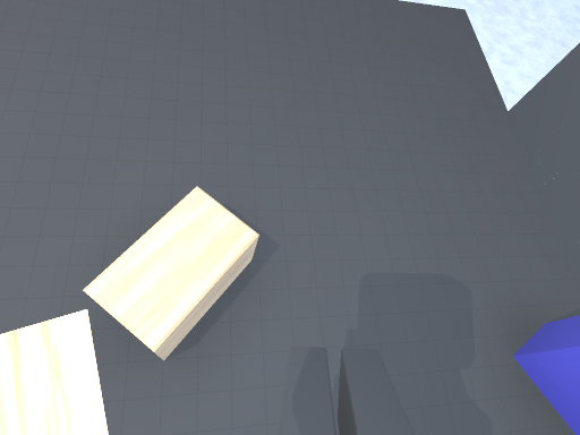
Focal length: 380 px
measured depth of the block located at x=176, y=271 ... 17.3 cm
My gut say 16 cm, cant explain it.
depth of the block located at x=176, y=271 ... 17.3 cm
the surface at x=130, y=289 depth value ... 16.6 cm
